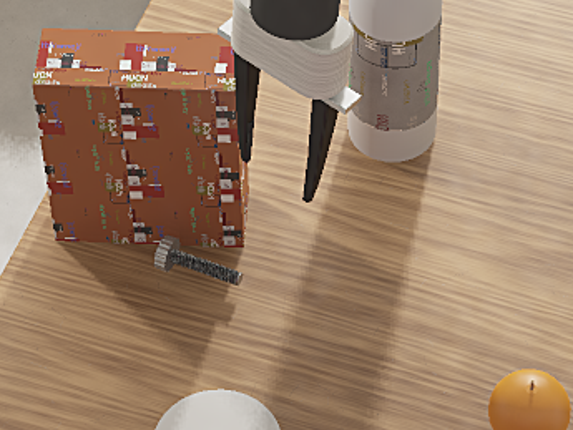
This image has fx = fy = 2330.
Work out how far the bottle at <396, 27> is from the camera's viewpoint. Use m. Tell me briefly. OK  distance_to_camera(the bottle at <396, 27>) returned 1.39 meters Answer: Based on your figure, 1.39 meters.
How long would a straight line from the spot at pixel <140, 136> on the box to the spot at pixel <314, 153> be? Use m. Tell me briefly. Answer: Straight line: 0.16 meters.
